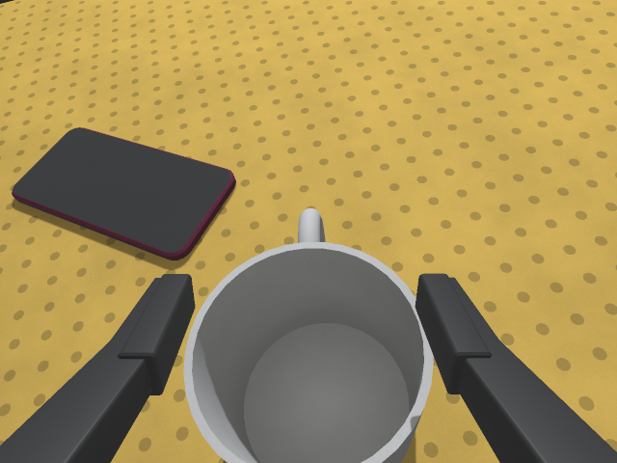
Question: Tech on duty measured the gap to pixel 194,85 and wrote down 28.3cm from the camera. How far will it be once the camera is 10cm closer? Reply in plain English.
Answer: It works out to 18.3cm.

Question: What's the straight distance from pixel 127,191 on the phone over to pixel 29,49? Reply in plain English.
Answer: The segment joining pixel 127,191 on the phone and pixel 29,49 has a length of 19.2cm.

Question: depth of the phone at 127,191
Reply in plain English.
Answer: Seen from the camera, the phone at 127,191 lies at a depth of 22.9cm.

